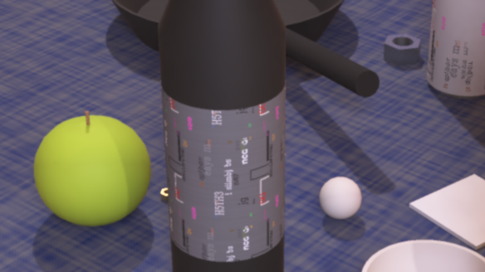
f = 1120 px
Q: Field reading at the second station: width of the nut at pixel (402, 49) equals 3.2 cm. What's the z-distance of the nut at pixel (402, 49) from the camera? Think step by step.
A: True span = 3.2 cm (your figure)
Opposite edges: (384, 49), (419, 49)
Apparent span = 419 − 384 = 35 px
Distance from the camera = focal length × true span / apparent span = 1120 × 3.2 / 35 = 102.4 cm
